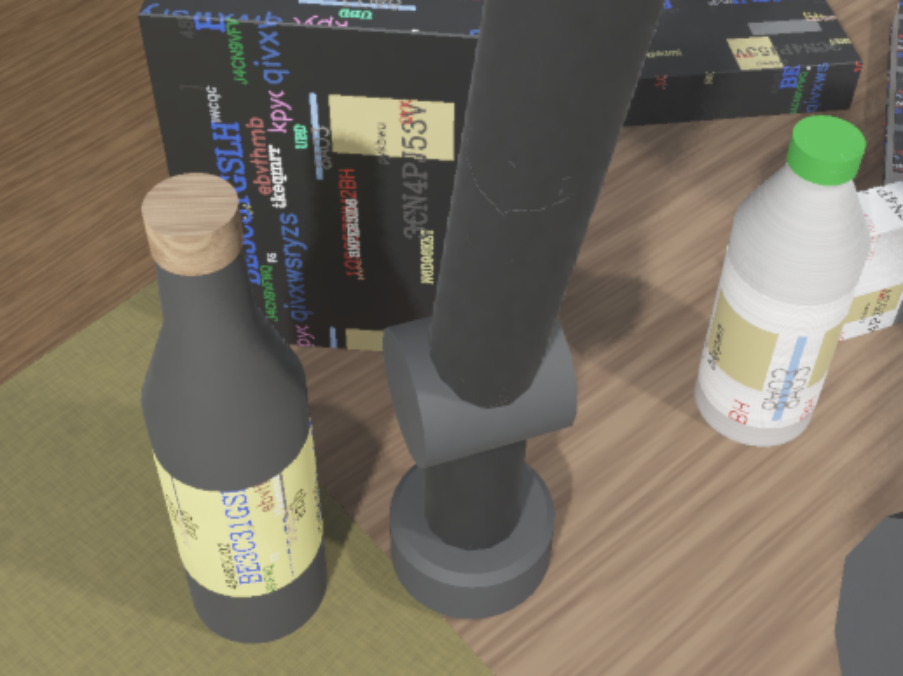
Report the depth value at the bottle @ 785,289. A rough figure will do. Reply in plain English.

About 55 centimetres.

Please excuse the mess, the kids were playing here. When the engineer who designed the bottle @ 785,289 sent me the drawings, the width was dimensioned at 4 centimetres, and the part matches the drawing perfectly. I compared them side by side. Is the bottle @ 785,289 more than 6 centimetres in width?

no

